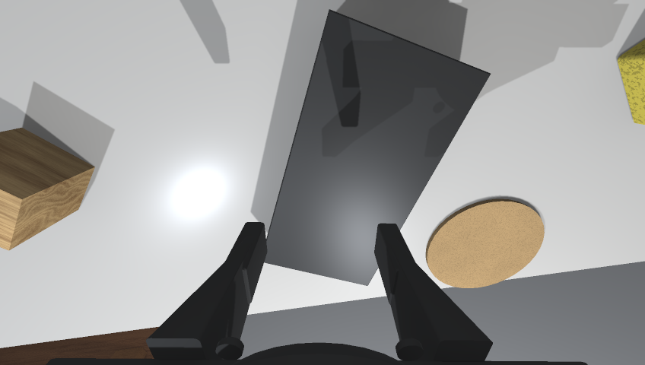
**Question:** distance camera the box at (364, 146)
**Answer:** ~14.1cm.

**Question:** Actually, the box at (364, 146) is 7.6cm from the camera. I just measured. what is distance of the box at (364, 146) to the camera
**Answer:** 7.6cm.

